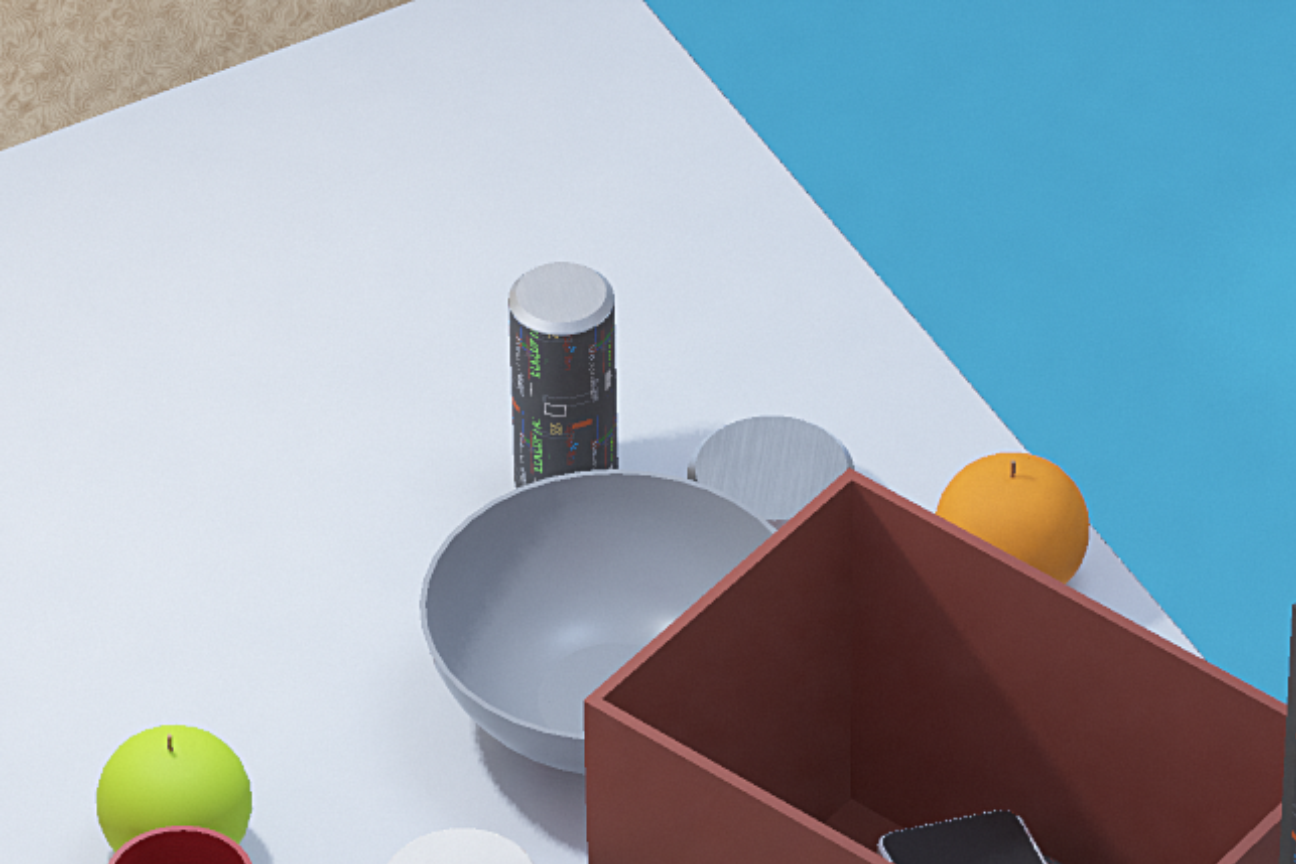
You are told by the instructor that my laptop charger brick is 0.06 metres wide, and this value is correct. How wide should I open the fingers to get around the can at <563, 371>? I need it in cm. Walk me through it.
Depth ≈ 457.8 cm
Endpoints: (510, 376), (615, 372)
Size in pixels = √((615 - 510)² + (376 - 372)²) = 105 px
Focal length ≈ 9140 px
Physical size = depth · size in pixels / focal length = 457.8 · 105 / 9140 = 5.3 cm
